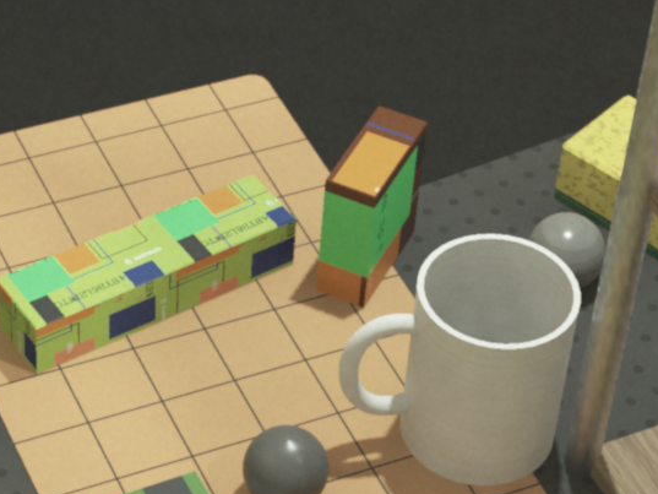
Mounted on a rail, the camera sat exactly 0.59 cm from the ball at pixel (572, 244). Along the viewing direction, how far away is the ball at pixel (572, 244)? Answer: About 126.7 cm, going by the photo. Is 0.59 cm a typo?
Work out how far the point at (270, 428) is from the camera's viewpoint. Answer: 115.6 cm.
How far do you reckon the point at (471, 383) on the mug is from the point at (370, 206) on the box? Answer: 13.1 cm.
